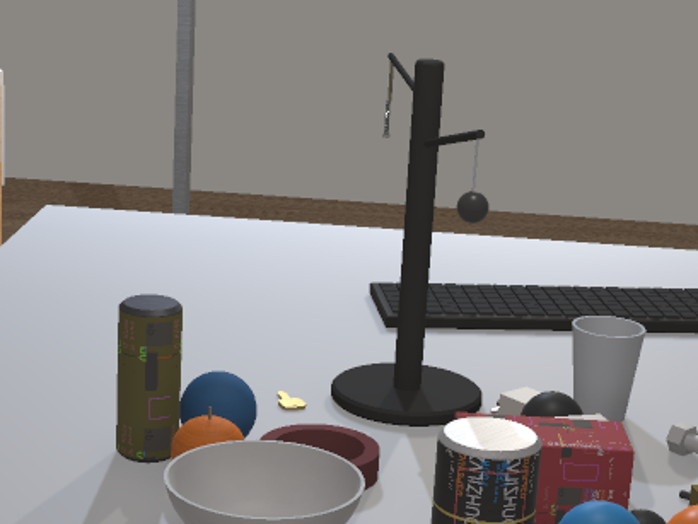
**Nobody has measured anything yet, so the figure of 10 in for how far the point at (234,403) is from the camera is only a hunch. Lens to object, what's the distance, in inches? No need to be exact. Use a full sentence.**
Seen from the camera, the point at (234,403) lies at a depth of 53 in.

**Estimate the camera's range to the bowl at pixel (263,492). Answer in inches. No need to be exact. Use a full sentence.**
The distance from the camera to the bowl at pixel (263,492) is 50 in.

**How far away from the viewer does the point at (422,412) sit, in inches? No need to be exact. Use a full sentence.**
The distance between the lens and the point at (422,412) is 58 in.

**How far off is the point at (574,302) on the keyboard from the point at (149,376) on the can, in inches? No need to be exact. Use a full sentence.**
From the point at (149,376) on the can to the point at (574,302) on the keyboard it is 26 in.

